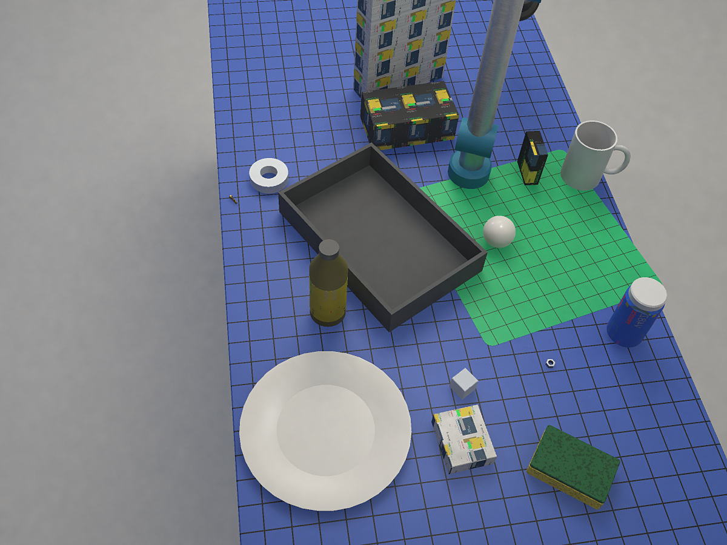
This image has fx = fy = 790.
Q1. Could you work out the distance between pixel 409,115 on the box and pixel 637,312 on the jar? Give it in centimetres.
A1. 56.5 cm

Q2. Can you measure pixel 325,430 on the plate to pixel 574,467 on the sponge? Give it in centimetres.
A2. 36.6 cm

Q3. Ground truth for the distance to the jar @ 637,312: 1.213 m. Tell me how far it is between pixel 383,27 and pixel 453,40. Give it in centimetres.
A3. 31.9 cm

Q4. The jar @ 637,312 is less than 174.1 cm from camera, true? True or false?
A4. True

